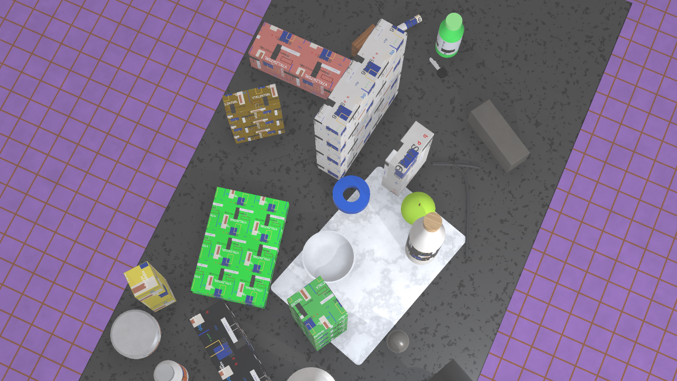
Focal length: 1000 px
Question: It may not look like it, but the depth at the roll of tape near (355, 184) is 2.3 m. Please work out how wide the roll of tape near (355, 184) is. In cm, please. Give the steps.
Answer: Depth = 230.0 cm (as stated)
Edge pixels: (332, 194), (369, 194)
Size in the image = 369 − 332 = 37 px
Actual size = depth × size in the image / focal length = 230.0 × 37 / 1000 = 8.5 cm
